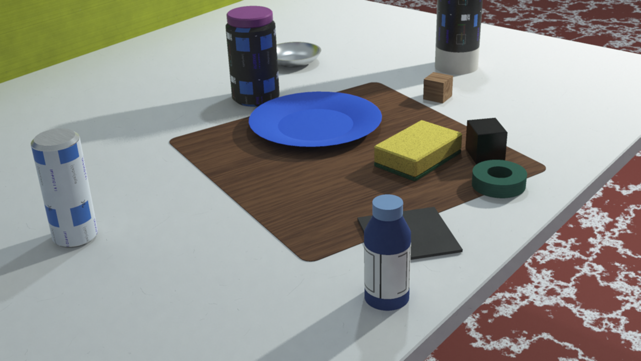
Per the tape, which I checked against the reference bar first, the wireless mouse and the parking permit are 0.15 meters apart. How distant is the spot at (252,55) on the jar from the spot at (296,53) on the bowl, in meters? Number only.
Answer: 0.254
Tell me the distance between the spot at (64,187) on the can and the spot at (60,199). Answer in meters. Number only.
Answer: 0.016
